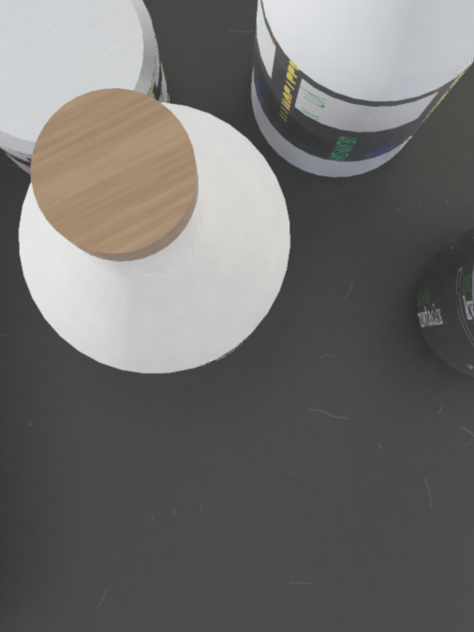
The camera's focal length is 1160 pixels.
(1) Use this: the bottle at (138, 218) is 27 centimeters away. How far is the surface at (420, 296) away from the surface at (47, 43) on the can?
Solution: ~25.1 centimeters
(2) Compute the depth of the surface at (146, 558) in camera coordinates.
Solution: ~65.5 centimeters
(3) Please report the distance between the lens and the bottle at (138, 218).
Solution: 27 centimeters
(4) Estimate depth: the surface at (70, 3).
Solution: ~52.2 centimeters
